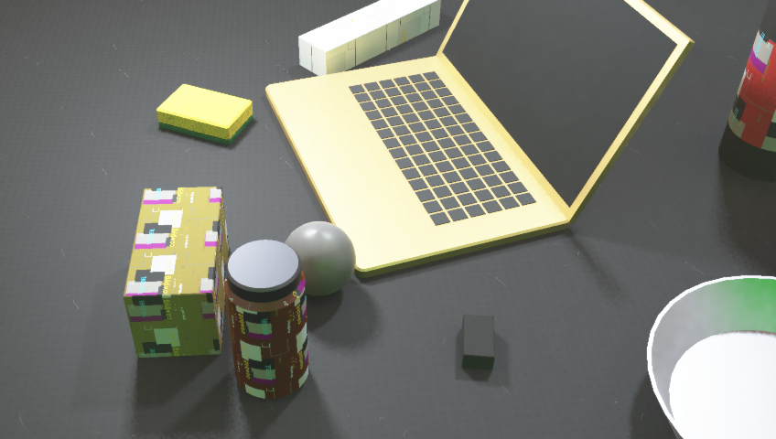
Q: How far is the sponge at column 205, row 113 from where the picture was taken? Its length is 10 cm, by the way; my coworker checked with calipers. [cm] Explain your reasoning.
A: True size = 10.0 cm (given)
Edges: (162, 103), (247, 124)
Size in the image = sqrt((247 - 162)^2 + (124 - 103)^2) = 88 px
Focal length: about 880 px
Distance from the camera = focal length * true size / size in the image = 880 * 10.0 / 88 = 100.0 cm
